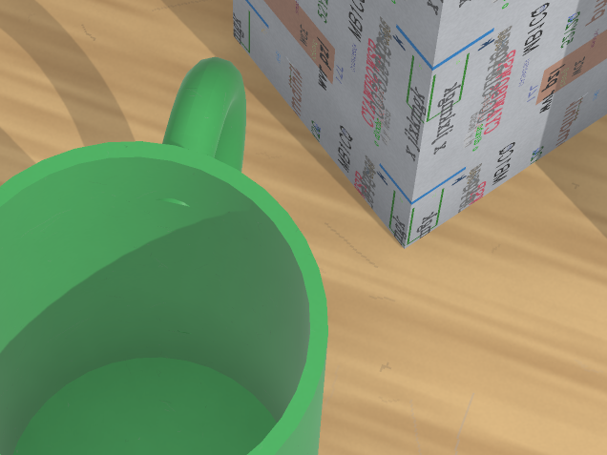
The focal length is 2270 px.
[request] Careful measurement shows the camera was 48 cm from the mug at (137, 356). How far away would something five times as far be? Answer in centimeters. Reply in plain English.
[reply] That would be 240 cm.
